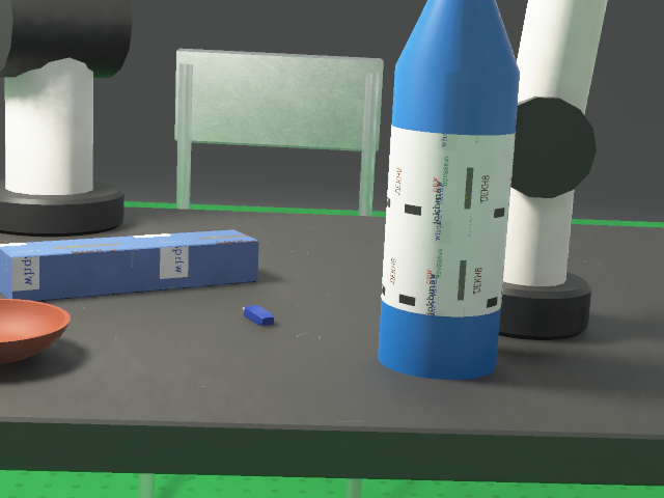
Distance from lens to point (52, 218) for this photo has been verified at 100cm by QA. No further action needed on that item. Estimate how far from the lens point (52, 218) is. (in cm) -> 100cm.
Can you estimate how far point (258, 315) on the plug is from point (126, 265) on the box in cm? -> 12.4cm.
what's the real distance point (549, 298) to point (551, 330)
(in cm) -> 2.2cm.
